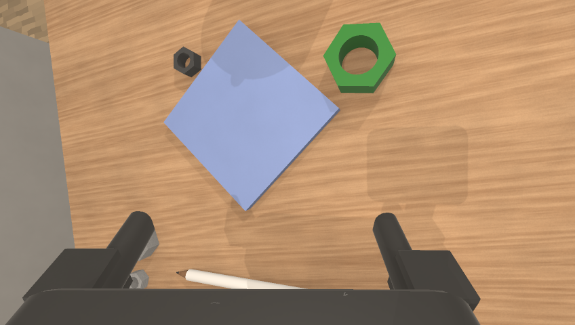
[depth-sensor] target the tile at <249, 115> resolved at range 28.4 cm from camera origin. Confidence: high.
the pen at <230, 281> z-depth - 29.6 cm
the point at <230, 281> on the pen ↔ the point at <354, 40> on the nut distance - 27.5 cm
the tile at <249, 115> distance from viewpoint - 28.4 cm
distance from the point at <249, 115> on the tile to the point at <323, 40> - 10.6 cm
